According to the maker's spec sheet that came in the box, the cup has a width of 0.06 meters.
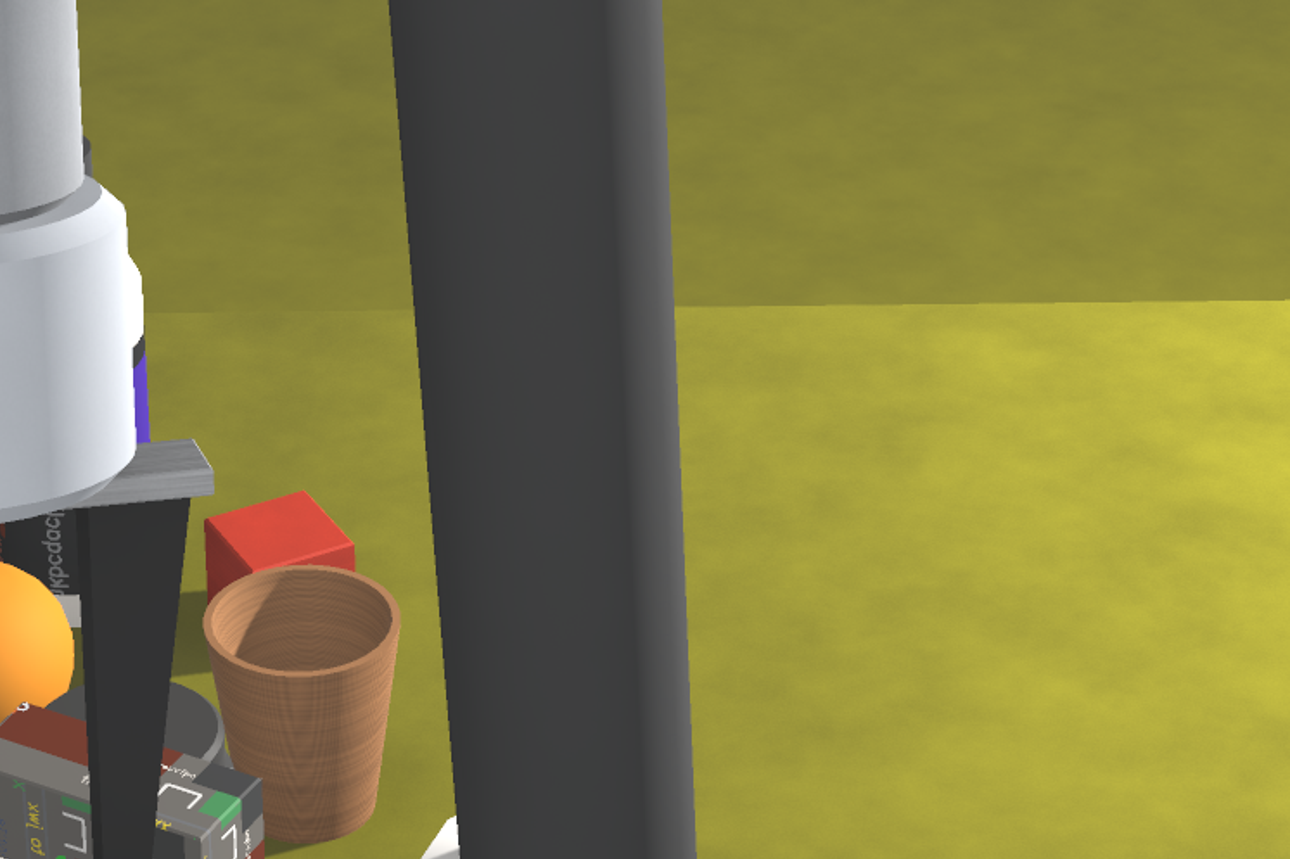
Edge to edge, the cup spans 0.06 meters.
